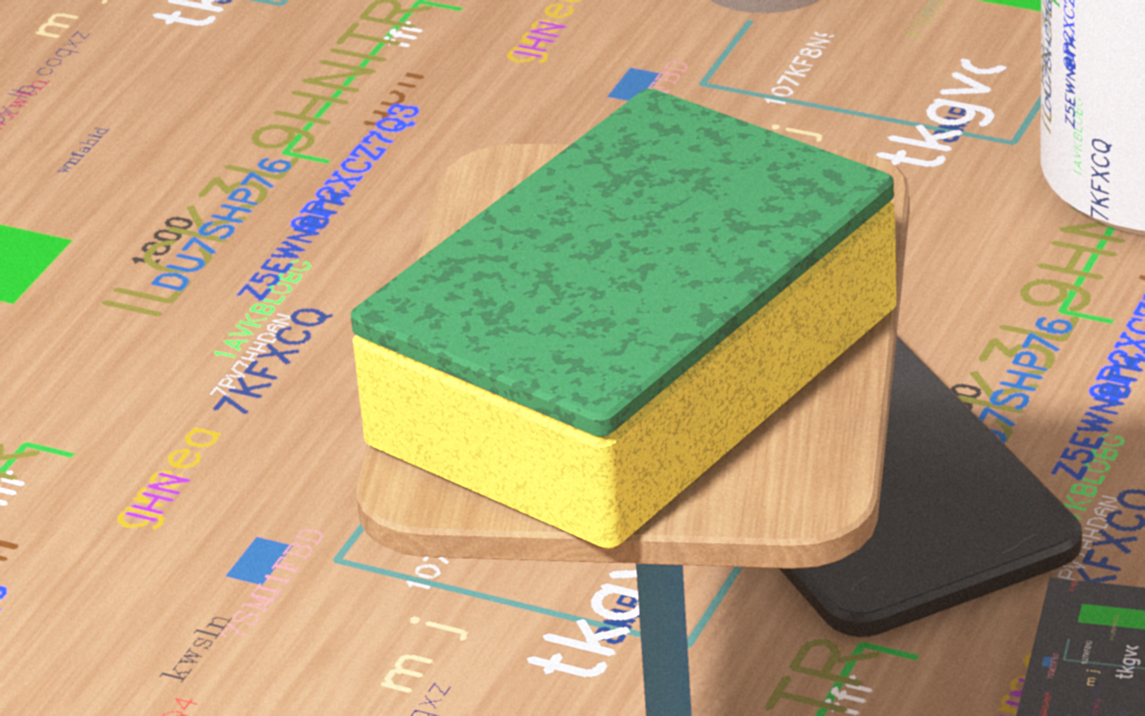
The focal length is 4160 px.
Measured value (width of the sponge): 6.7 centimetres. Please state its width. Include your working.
Actual span ≈ 6.7 cm (your figure)
No estimate is needed, so the answer is 6.7 cm.
